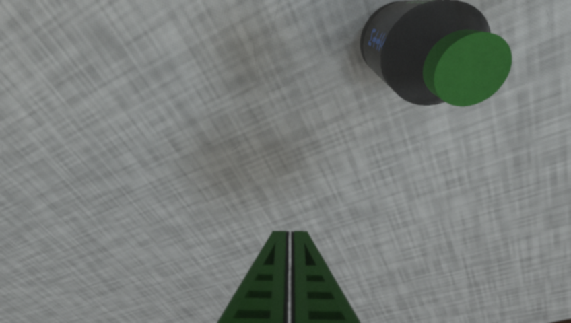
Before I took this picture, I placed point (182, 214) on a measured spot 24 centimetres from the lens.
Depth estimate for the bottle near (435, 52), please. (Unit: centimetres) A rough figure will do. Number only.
9
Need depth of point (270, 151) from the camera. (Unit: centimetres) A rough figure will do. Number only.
21
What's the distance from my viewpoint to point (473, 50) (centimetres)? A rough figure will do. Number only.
9
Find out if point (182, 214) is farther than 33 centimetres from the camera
No.
